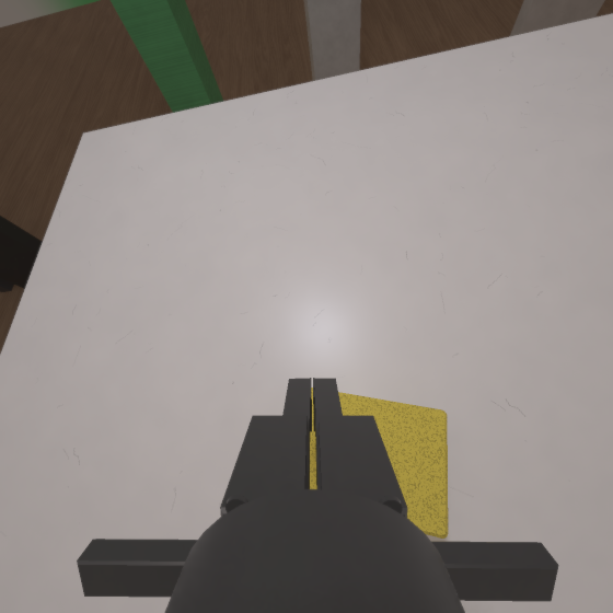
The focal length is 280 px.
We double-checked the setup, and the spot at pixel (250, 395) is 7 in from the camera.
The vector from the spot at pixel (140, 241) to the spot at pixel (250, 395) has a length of 7 in.
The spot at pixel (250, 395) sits 7 in from the camera.
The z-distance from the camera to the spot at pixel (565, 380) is 6 in.
